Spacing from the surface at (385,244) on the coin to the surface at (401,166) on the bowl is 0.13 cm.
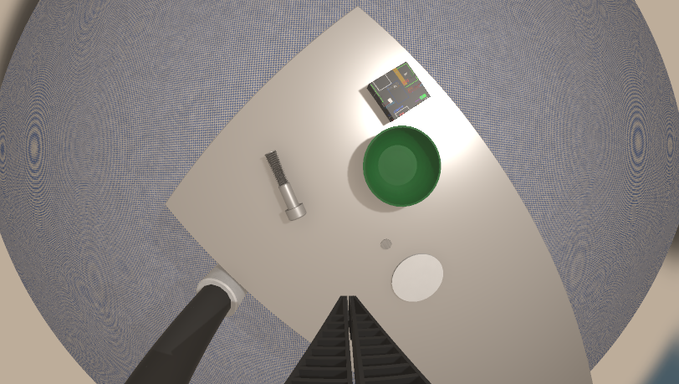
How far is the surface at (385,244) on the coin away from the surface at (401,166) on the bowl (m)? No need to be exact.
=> I think there's been a mix-up: it looks like 0.13m, not 0.13 cm.
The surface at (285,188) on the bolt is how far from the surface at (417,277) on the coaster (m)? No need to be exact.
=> That's roughly 0.28m.
